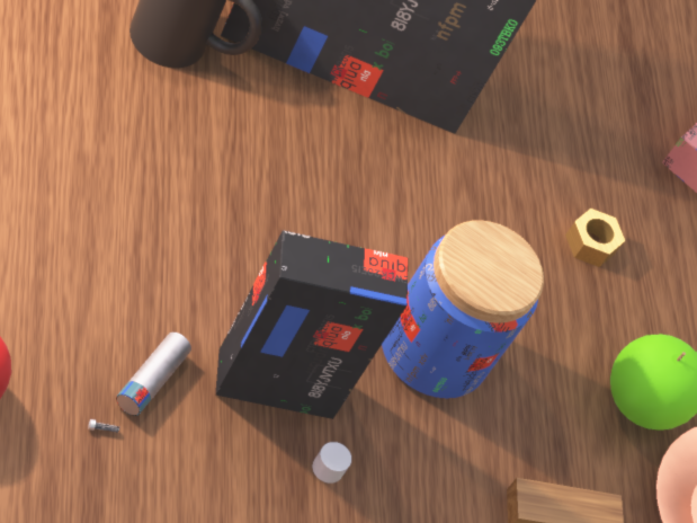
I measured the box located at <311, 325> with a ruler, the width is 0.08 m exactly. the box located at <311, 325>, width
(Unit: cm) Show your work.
Real size ≈ 8.0 cm (as stated)
So the width is 8.0 cm.
